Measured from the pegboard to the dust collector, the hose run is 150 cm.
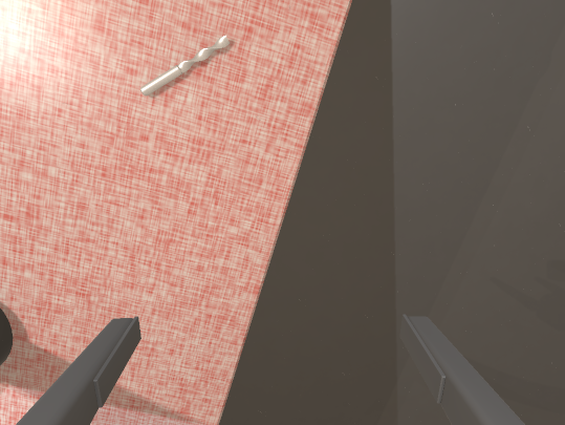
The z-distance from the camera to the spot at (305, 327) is 99 cm.
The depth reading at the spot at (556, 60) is 80 cm.
